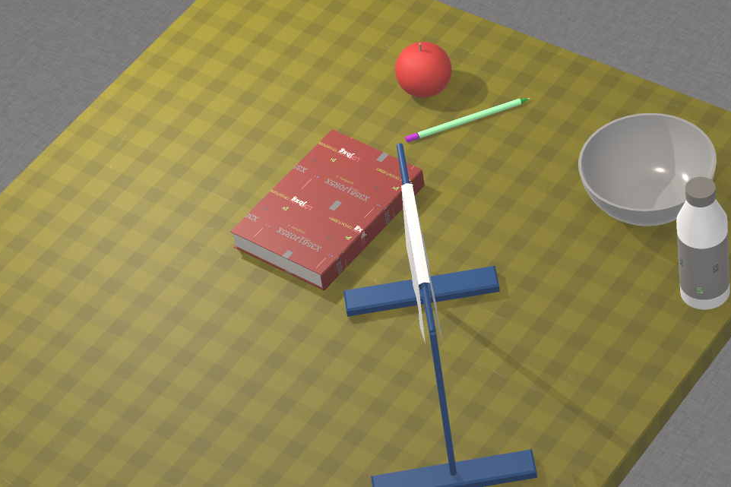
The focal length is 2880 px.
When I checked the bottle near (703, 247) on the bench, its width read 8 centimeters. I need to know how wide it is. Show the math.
Physical size = 8.0 cm, as given
There's nothing to calculate: the width is 8.0 cm.
